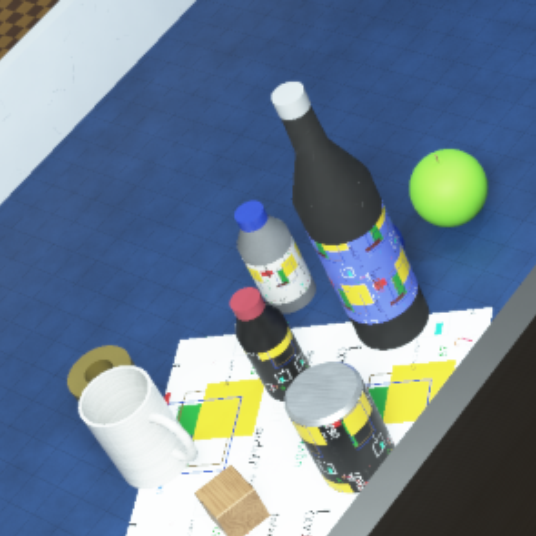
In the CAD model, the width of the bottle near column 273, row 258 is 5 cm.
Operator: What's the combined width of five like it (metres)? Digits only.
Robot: 0.25
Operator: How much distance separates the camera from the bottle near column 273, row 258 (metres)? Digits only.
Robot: 1.66
